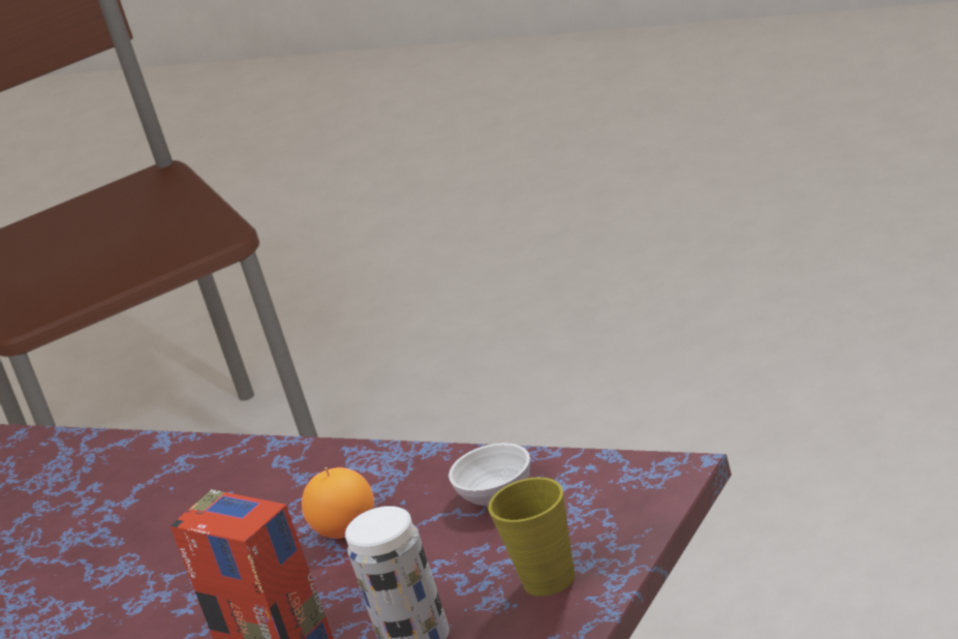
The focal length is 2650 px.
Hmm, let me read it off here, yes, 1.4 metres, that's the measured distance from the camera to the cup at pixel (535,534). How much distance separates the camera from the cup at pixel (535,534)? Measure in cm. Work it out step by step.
Depth ≈ 140.0 cm (as stated)
No estimate is needed, so the answer is 140.0 cm.
